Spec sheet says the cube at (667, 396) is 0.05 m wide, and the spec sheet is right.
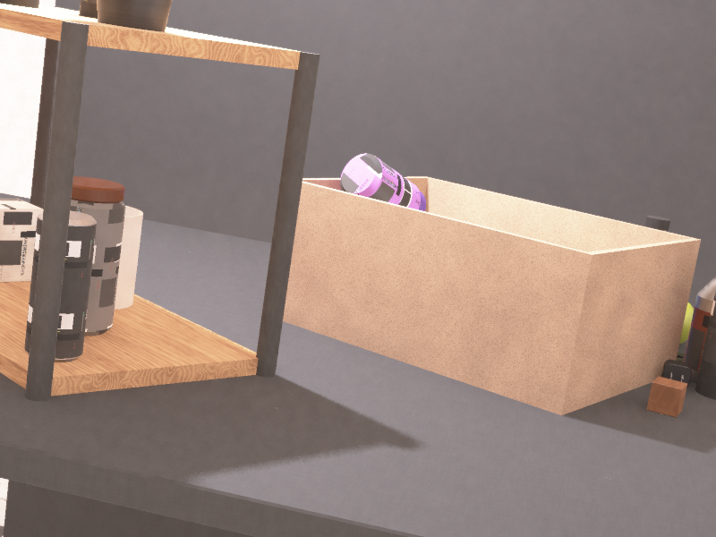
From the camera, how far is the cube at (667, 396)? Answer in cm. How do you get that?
Actual size = 5.0 cm (as stated)
Opposite edges: (650, 392), (683, 401)
Size in pixels = √((683 - 650)² + (401 - 392)²) = 34 px
Focal length ≈ 1210 px
Depth = focal length × actual size / size in pixels = 1210 × 5.0 / 34 = 177.9 cm
